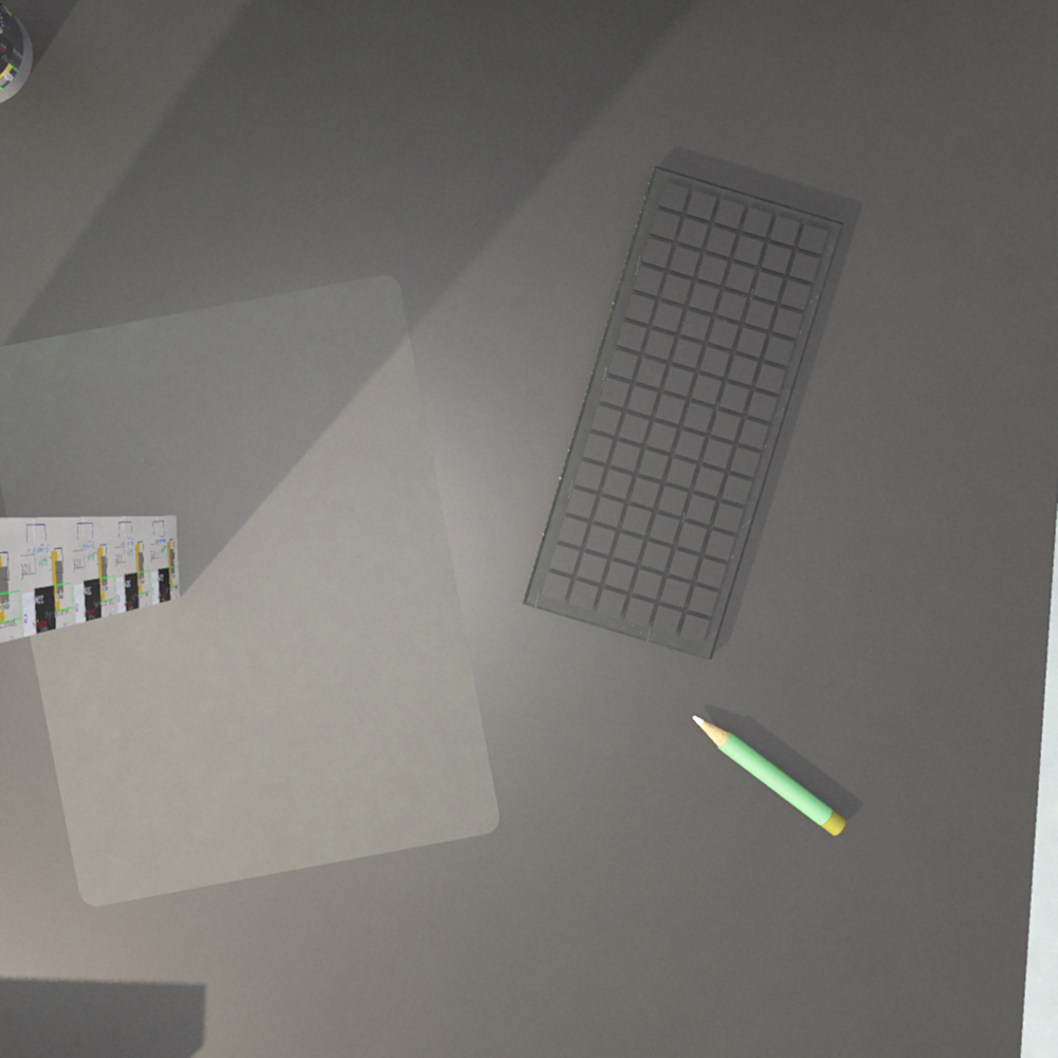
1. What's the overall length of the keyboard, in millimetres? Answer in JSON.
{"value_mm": 299}
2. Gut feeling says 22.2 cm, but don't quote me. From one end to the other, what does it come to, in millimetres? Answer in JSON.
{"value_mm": 299}
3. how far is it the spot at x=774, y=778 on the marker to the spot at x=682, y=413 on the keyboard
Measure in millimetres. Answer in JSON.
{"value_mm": 248}
